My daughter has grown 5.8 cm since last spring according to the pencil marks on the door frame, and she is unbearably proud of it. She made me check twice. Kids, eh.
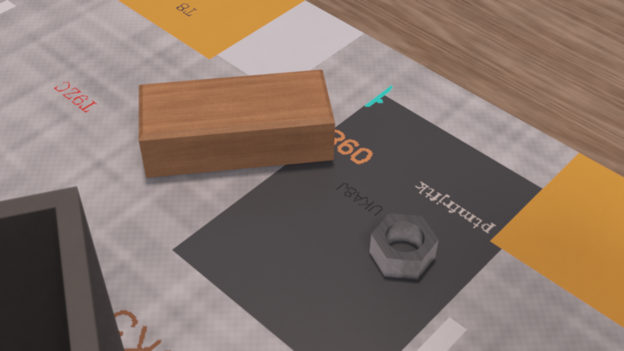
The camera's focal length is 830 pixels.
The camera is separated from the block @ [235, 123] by 24.5 cm.
